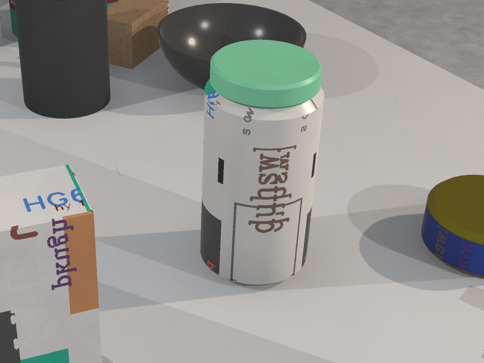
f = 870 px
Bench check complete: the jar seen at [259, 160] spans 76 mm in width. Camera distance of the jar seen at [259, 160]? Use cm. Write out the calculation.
Physical size = 7.6 cm, as given
Edge pixels: (203, 160), (316, 164)
Size in pixels = sqrt((316 - 203)**2 + (164 - 160)**2) = 113 px
Depth = focal length * physical size / size in pixels = 870 * 7.6 / 113 = 58.5 cm
